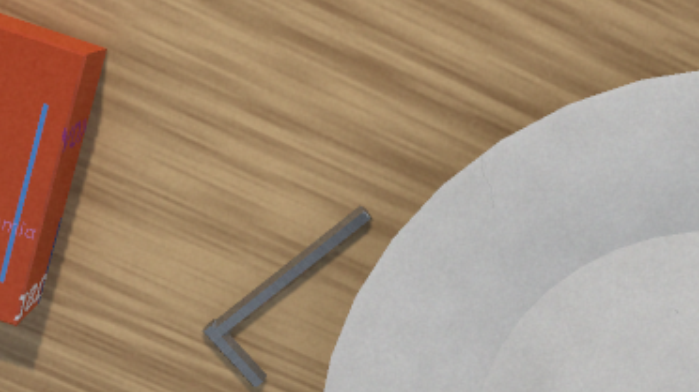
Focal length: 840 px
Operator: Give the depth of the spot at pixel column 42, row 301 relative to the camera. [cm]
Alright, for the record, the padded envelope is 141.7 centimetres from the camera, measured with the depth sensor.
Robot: About 26 centimetres.
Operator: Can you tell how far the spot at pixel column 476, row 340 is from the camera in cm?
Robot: Around 25.7 centimetres.
